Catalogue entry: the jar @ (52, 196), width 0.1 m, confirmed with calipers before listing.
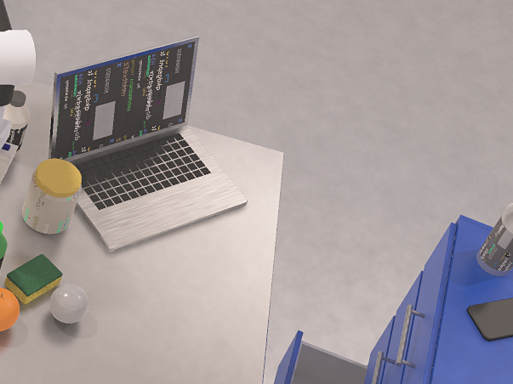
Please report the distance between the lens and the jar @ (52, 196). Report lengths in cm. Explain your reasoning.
True size ~ 10.0 cm (given)
Opposite edges: (29, 188), (75, 204)
Apparent size = sqrt((75 - 29)**2 + (204 - 188)**2) = 49 px
Focal length ~ 1540 px
Depth = focal length * true size / apparent size = 1540 * 10.0 / 49 = 314.3 cm
